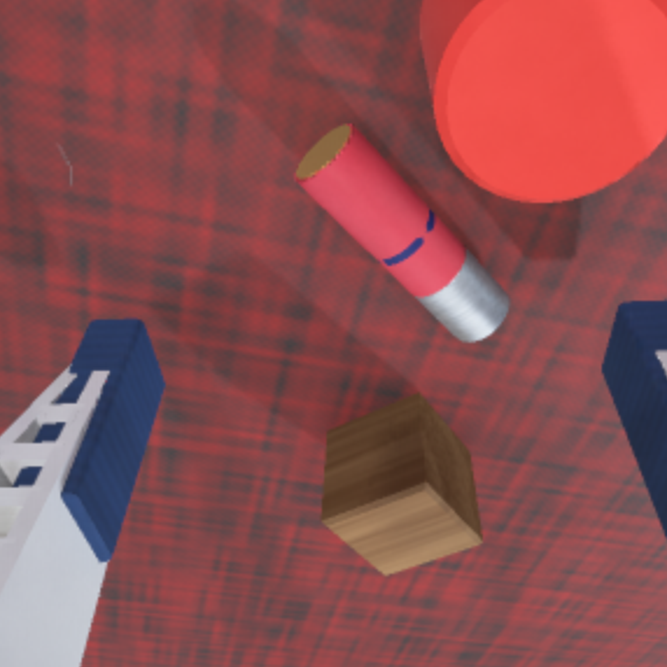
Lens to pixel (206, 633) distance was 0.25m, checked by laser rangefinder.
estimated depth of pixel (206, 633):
0.25m
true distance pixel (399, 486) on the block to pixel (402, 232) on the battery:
0.06m
